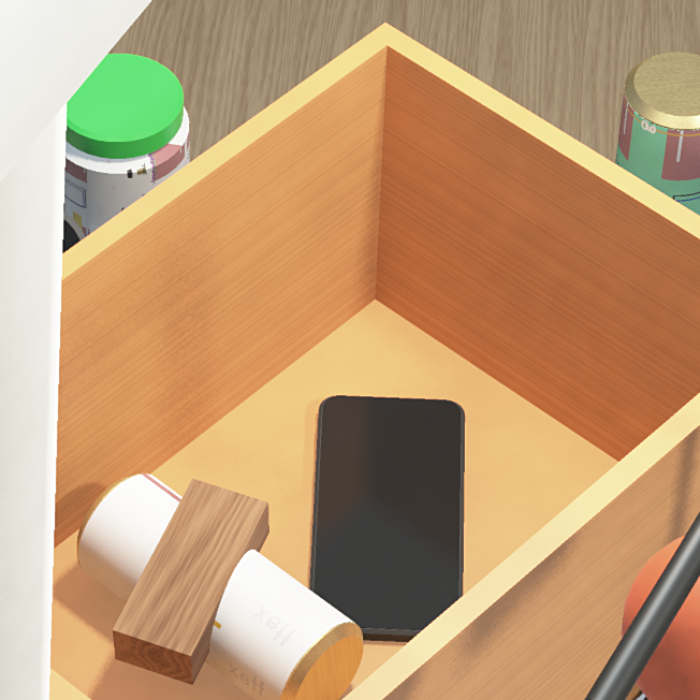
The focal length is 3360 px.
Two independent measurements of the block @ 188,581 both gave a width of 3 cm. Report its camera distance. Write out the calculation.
Physical size = 3.0 cm, as given
Opposite edges: (150, 559), (221, 595)
Apparent size = sqrt((221 - 150)**2 + (595 - 559)**2) = 80 px
Depth = focal length * physical size / apparent size = 3360 * 3.0 / 80 = 126.0 cm
